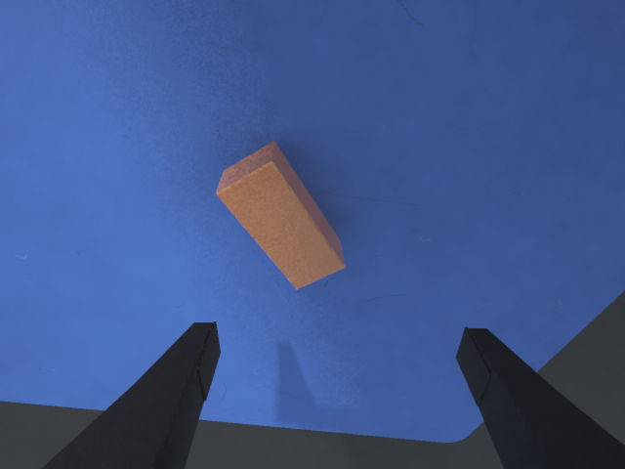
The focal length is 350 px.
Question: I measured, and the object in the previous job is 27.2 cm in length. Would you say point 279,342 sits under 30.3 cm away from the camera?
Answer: yes

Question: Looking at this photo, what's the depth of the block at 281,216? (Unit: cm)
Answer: Somewhere near 13.1 cm.

